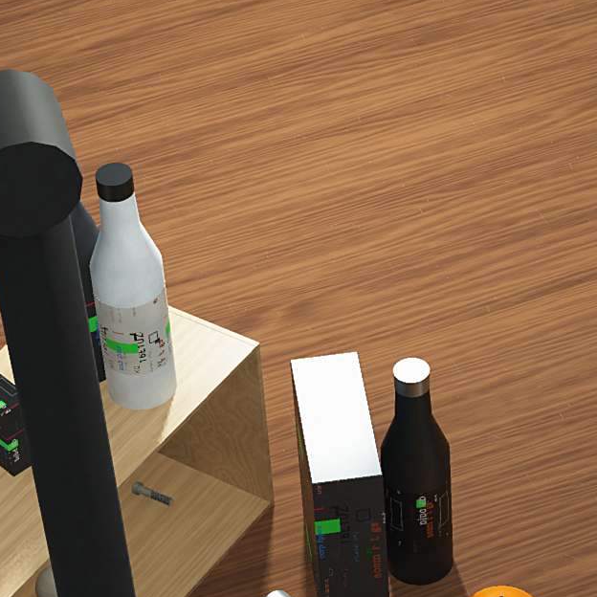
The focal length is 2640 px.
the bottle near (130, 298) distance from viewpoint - 2.16 m
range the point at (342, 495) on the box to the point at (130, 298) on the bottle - 0.24 m
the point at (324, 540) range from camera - 2.21 m
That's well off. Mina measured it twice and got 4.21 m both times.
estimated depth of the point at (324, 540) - 4.21 m
